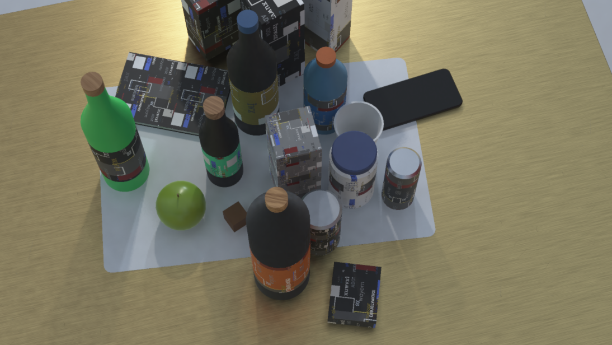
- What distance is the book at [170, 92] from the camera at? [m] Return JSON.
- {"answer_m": 1.77}
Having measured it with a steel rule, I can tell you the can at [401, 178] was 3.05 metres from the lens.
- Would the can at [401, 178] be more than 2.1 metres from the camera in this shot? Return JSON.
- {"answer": true}
